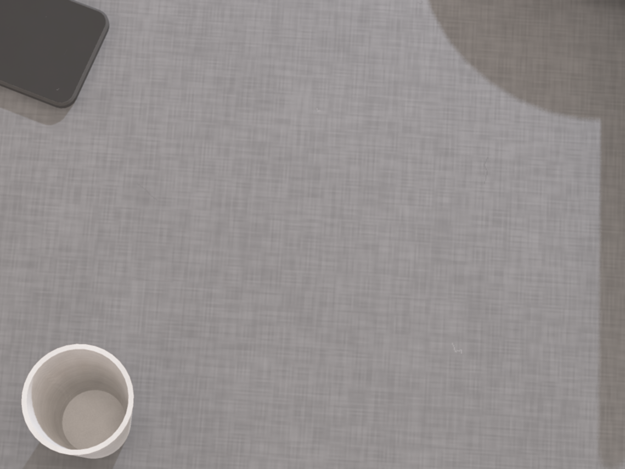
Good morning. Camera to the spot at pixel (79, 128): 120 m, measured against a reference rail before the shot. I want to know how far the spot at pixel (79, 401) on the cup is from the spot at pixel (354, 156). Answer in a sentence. It comes to 25.1 centimetres.
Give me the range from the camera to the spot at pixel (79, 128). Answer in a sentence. Roughly 116.5 centimetres. The 120 m figure must have the wrong number or unit.
